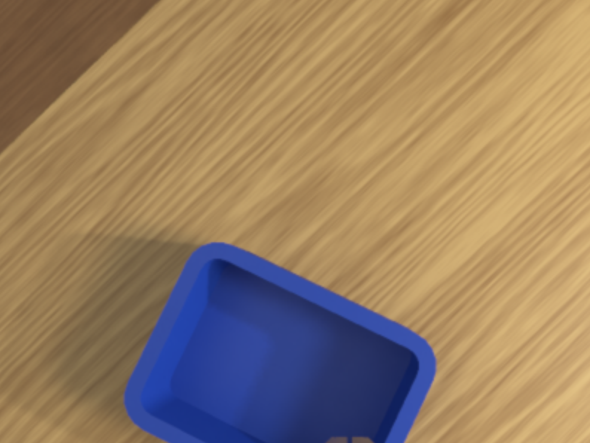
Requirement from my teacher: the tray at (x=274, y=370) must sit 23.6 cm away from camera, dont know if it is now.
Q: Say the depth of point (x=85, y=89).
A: 30.8 cm.
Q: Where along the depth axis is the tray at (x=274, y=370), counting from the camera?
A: 26.8 cm.
